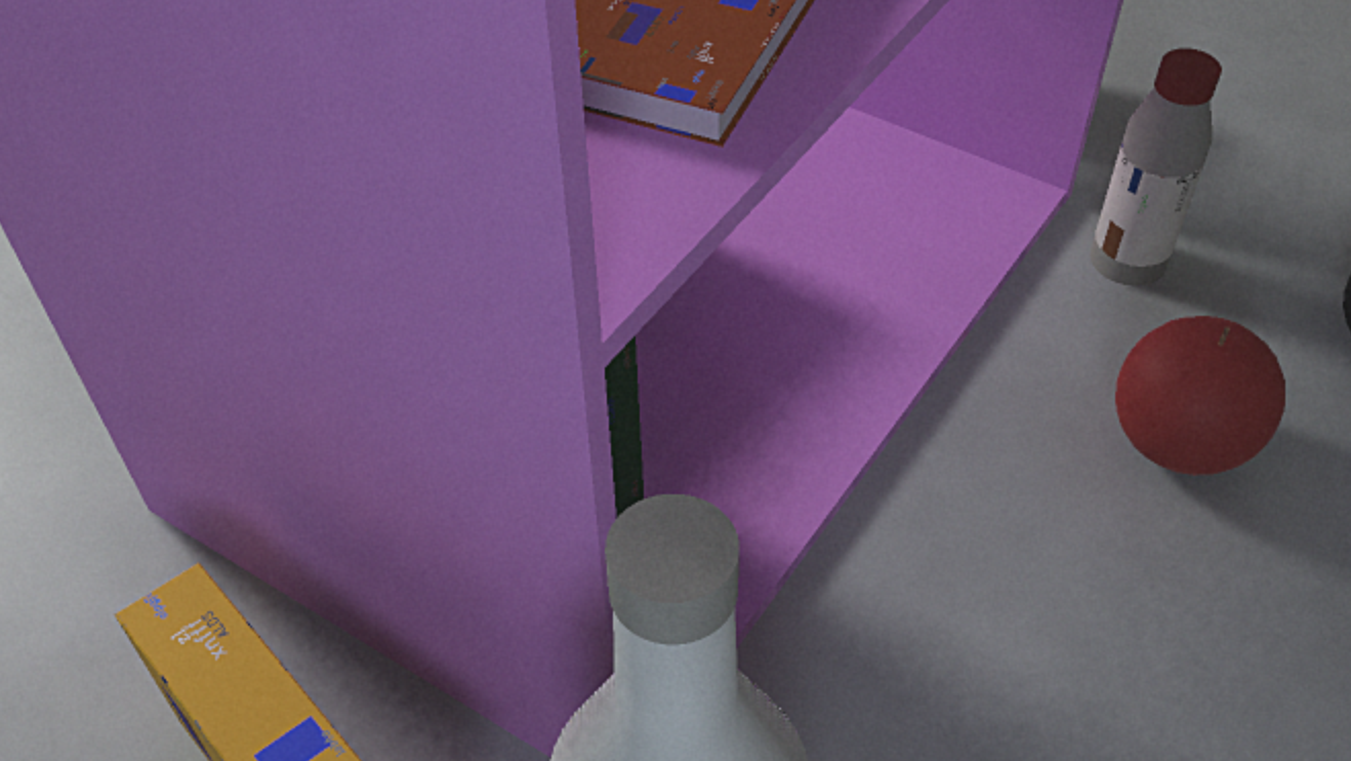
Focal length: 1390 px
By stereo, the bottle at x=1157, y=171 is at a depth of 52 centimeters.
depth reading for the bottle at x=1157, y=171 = 52 centimeters
